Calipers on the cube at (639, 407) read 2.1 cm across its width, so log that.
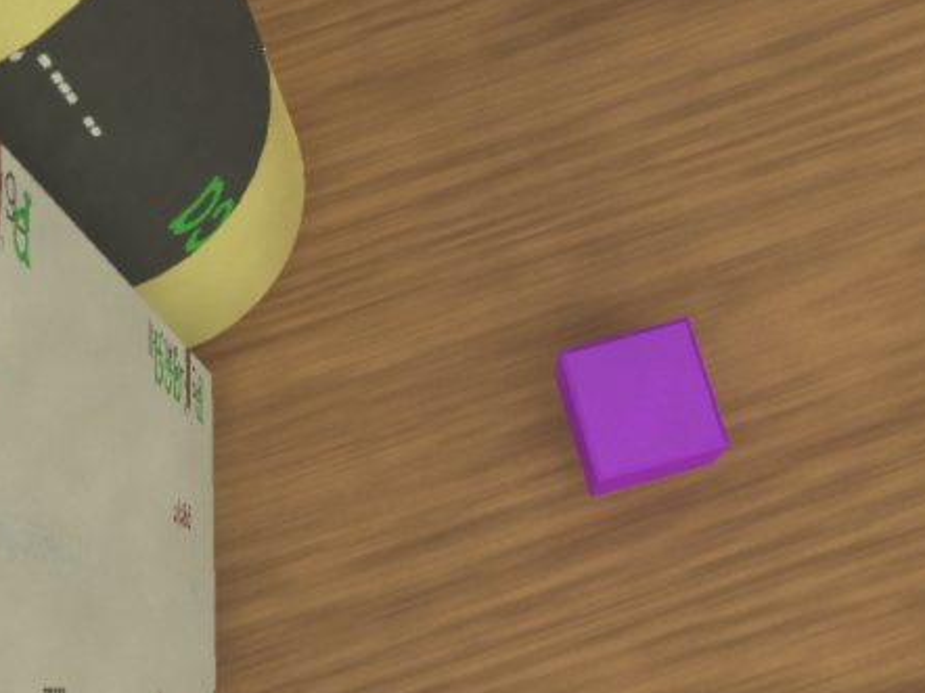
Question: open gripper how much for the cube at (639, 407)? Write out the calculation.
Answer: Actual size = 2.1 cm (from the question)
There's nothing to calculate: the width is 2.1 cm.
